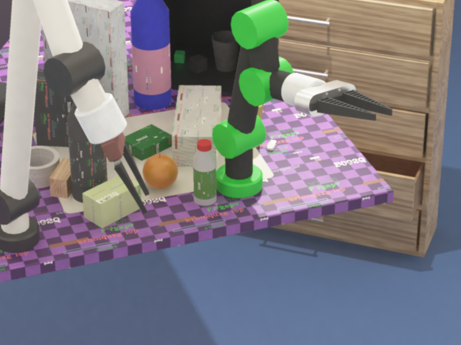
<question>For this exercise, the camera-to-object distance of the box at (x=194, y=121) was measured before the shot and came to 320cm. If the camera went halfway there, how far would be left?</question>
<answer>Going by the figure you gave, it's 160cm.</answer>
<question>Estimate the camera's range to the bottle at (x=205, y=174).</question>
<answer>The bottle at (x=205, y=174) is at a depth of 301cm.</answer>
